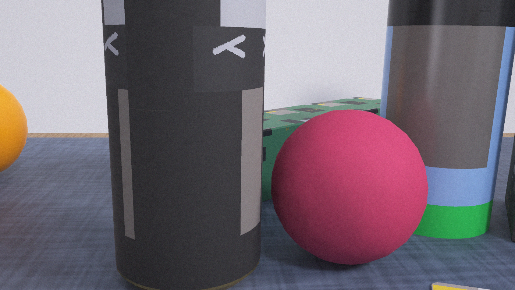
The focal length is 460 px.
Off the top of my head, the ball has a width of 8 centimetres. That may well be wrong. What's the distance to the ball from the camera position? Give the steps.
True span ≈ 5.5 cm
Edges: (275, 212), (423, 161)
Span in the image = √((423 - 275)² + (212 - 161)²) = 157 px
Distance = focal length × true span / span in the image = 460 × 5.5 / 157 = 16.1 cm
